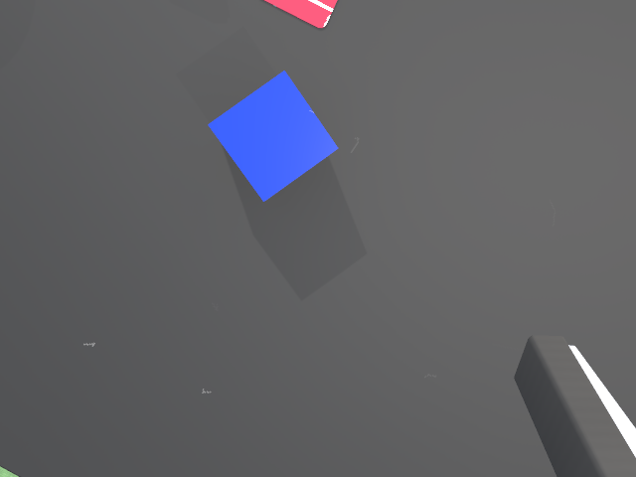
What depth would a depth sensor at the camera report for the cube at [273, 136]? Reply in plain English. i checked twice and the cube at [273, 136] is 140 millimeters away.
The camera is 140 millimeters from the cube at [273, 136].
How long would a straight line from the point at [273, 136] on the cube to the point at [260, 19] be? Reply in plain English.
It comes to 50 millimeters.
